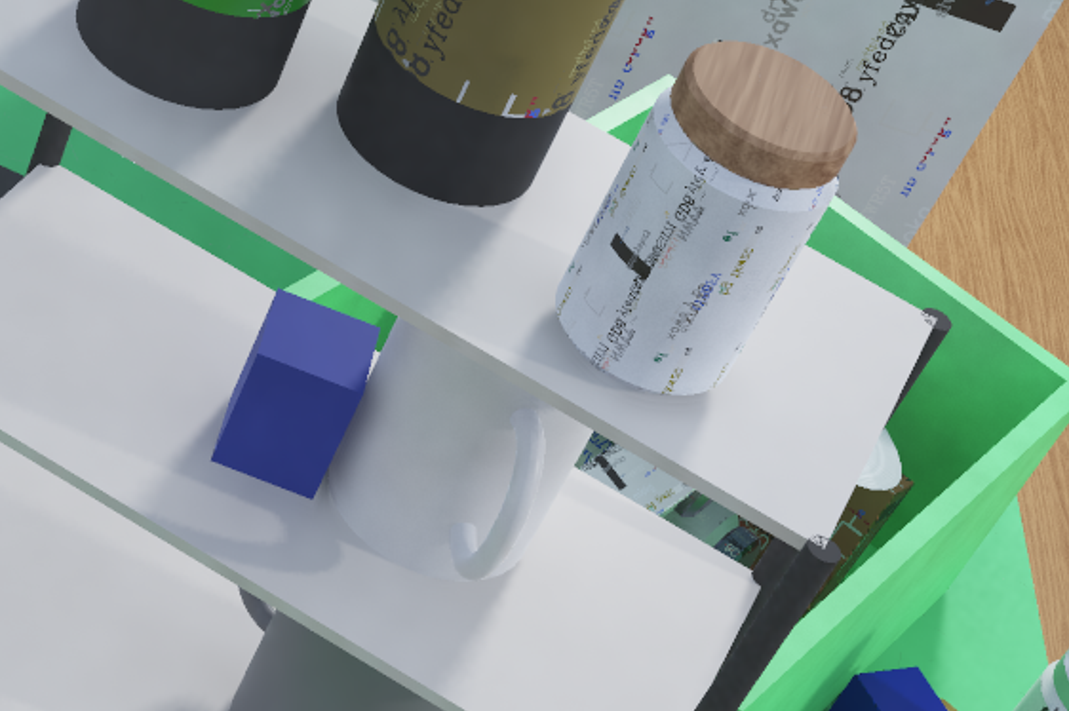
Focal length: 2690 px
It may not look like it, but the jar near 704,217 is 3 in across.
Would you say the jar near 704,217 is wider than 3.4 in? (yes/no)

no

